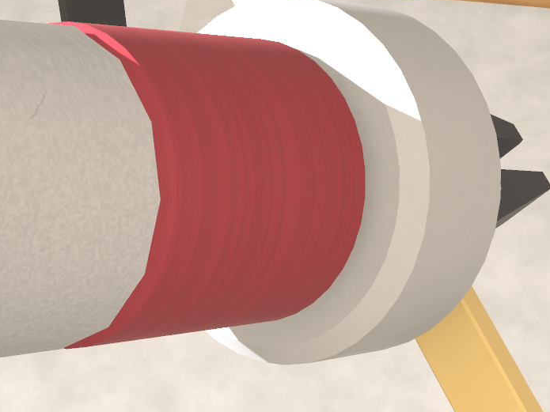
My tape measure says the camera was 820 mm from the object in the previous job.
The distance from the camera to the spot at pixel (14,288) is 181 mm.
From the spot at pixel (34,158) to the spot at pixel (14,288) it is 17 mm.
